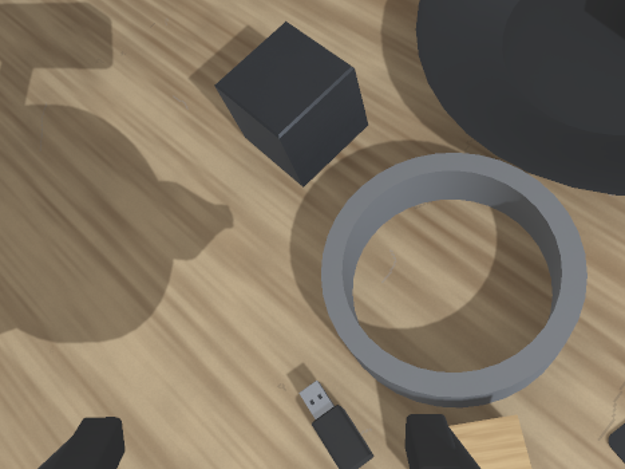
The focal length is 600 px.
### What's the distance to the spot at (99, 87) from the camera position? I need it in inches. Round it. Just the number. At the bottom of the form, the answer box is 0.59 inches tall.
12

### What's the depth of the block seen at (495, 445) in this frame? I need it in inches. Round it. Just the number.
7

